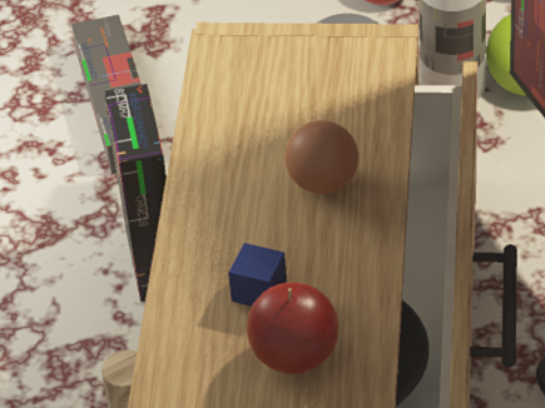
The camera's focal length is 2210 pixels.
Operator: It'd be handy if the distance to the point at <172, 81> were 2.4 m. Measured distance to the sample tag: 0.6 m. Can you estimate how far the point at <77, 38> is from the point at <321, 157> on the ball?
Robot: Around 0.5 m.
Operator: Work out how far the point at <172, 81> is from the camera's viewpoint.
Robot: I'd say 2.1 m.
